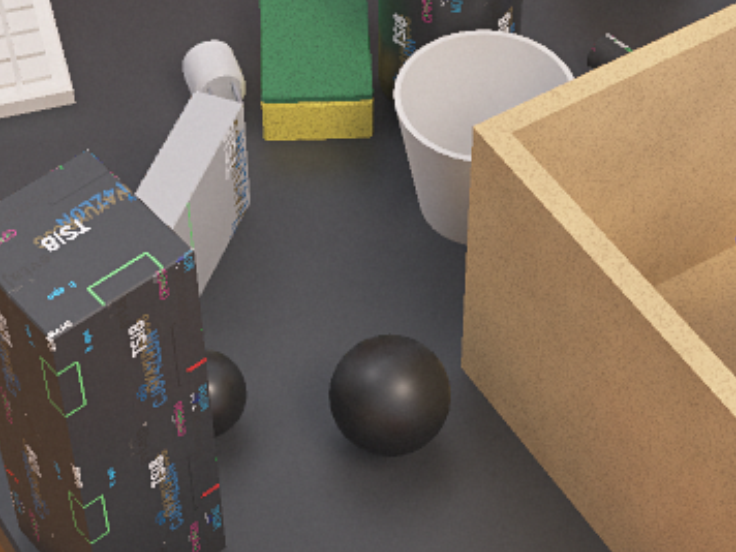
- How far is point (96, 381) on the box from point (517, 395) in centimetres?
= 24.4
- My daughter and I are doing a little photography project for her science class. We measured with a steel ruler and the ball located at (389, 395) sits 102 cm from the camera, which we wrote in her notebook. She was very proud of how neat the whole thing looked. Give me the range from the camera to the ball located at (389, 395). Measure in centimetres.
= 102
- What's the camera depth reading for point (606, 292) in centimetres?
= 91
